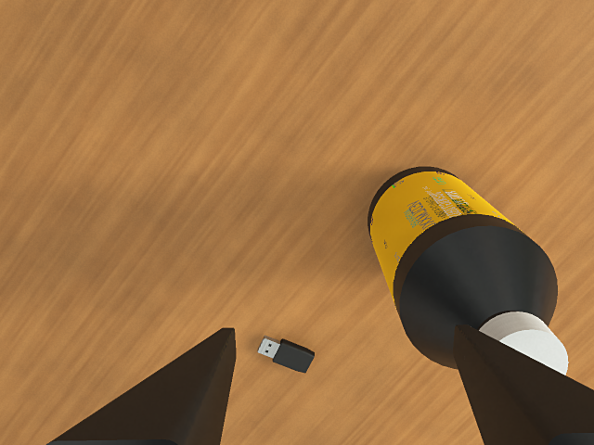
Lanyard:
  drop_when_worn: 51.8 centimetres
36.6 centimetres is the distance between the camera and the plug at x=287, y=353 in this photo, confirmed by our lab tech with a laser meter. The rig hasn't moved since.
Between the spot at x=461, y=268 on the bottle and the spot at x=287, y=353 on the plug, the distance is 18.4 centimetres.
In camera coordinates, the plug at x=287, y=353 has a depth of 36.6 centimetres.
